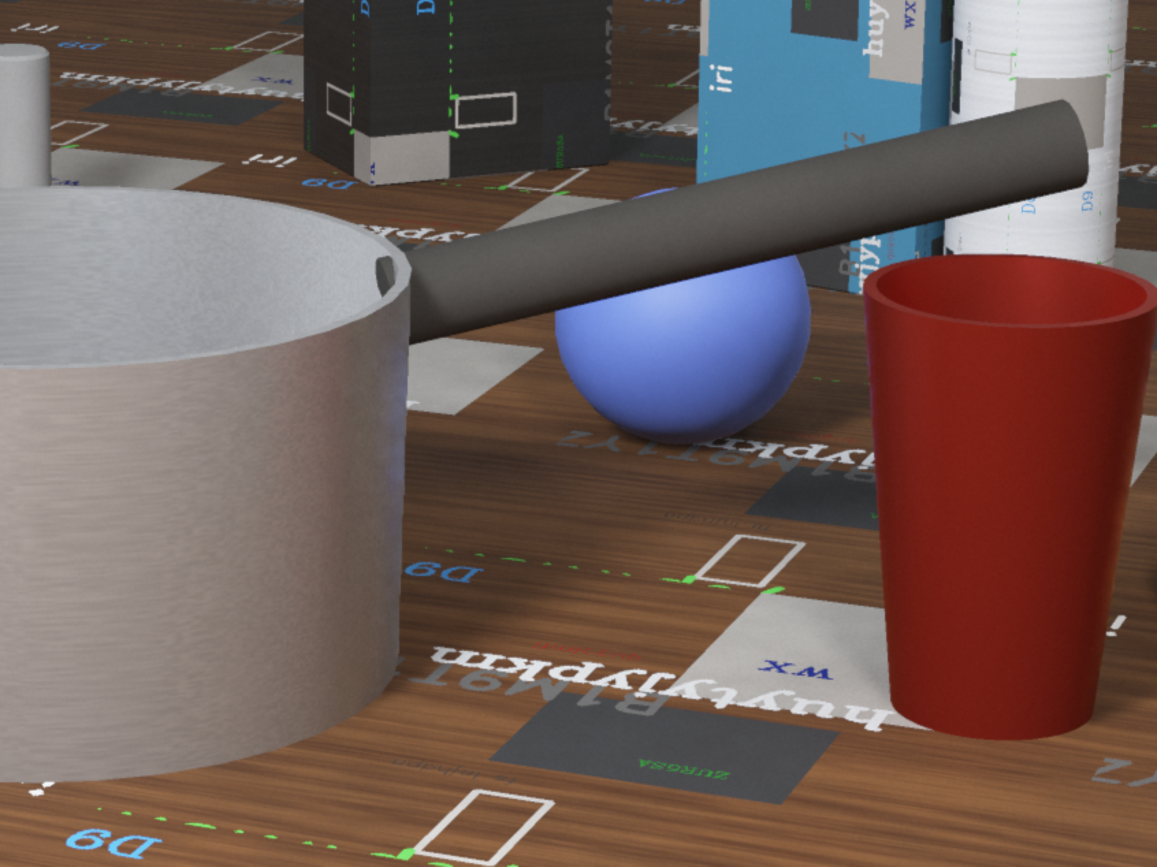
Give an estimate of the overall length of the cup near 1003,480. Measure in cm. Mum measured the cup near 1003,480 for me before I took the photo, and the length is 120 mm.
12 centimetres
